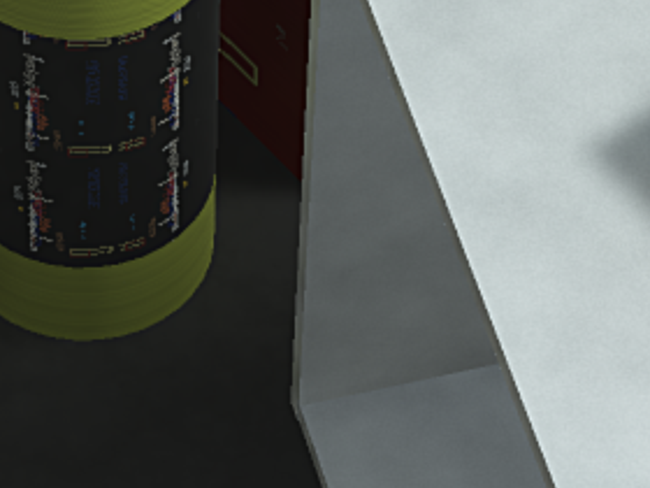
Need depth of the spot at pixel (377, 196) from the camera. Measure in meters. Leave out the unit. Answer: 1.3
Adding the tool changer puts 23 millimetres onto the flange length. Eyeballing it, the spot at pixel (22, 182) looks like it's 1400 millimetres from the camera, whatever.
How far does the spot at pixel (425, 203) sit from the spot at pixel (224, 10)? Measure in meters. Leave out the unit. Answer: 0.15
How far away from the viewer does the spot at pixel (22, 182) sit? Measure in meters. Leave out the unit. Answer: 1.34
